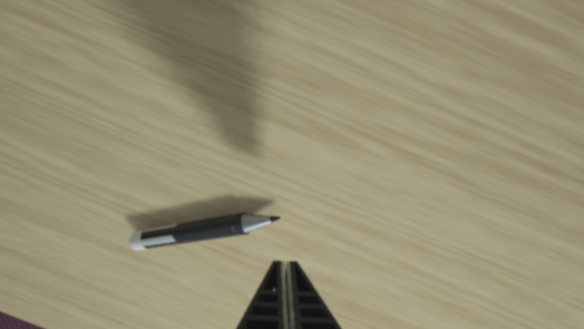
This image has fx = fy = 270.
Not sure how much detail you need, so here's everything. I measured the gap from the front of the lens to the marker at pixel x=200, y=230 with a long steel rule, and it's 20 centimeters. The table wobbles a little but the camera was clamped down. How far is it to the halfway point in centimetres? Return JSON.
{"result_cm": 10}
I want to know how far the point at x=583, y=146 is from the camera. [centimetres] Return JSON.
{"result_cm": 15}
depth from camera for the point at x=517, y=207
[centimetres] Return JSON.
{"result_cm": 17}
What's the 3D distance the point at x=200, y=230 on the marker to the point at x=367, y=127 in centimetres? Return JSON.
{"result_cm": 14}
